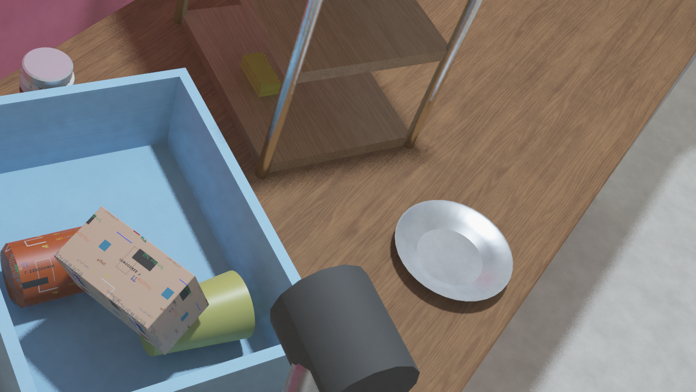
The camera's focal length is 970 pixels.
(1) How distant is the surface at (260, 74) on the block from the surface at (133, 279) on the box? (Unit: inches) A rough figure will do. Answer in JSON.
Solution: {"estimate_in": 18}
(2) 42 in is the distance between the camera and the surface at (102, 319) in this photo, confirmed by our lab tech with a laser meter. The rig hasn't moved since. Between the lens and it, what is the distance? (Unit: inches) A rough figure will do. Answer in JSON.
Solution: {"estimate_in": 42}
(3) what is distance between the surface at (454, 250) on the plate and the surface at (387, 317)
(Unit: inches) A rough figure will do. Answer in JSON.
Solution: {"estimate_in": 25}
